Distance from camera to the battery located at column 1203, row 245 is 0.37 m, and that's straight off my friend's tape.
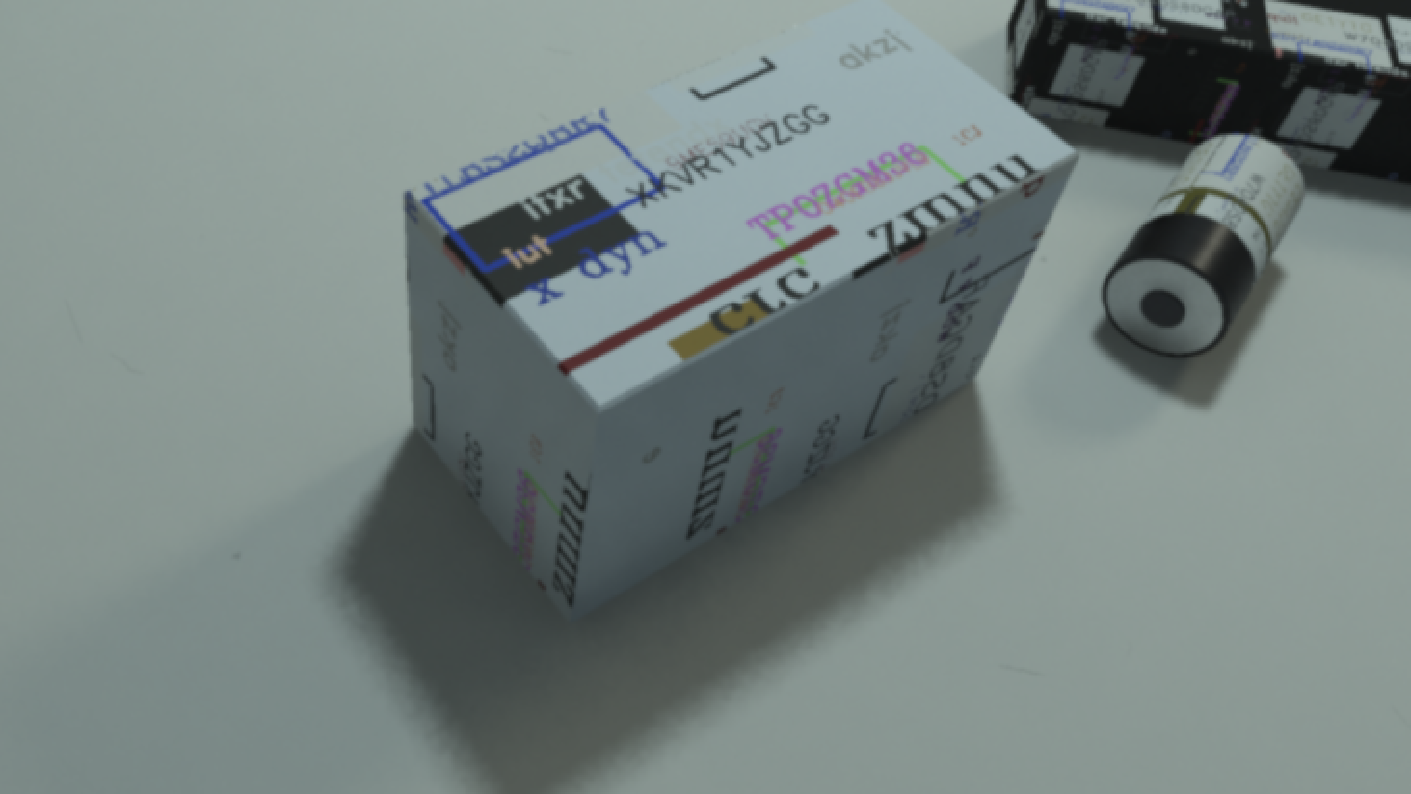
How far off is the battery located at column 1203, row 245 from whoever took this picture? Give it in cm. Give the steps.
Distance ≈ 37.0 cm (from the question)
No estimate is needed, so the answer is 37.0 cm.
